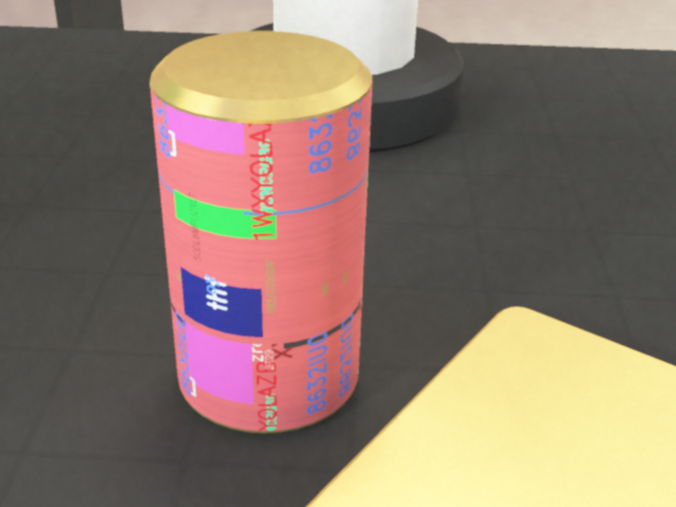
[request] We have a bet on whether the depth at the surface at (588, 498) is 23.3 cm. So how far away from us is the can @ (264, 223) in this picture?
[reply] The camera is 25.6 cm from the can @ (264, 223).
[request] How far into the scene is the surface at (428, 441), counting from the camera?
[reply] Estimated at 28.7 cm.
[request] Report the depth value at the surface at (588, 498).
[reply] Somewhere near 26.9 cm.
